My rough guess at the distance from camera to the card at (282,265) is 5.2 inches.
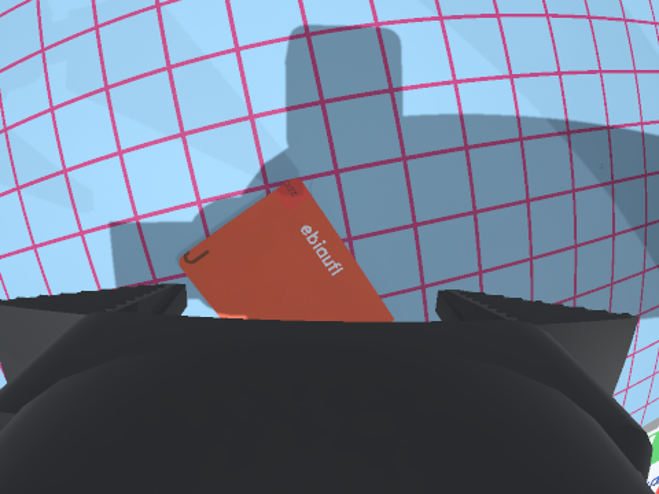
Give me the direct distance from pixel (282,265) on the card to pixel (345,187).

1.4 inches.

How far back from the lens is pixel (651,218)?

6.3 inches.

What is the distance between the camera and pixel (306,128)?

5.3 inches.

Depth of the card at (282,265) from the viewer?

5.8 inches.

